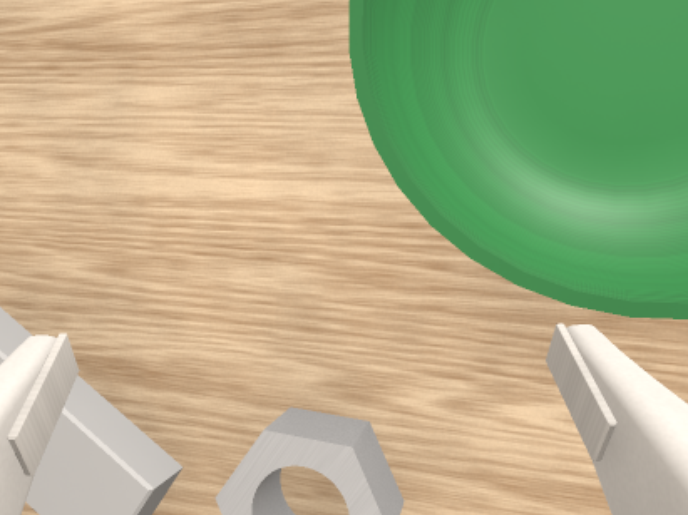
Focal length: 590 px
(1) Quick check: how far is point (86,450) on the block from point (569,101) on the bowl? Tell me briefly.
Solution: Around 154 mm, point to point.
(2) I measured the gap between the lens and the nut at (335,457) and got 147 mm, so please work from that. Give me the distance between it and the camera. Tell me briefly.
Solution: 147 mm, as you mentioned.
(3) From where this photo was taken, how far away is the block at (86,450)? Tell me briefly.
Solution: The depth is 169 mm.
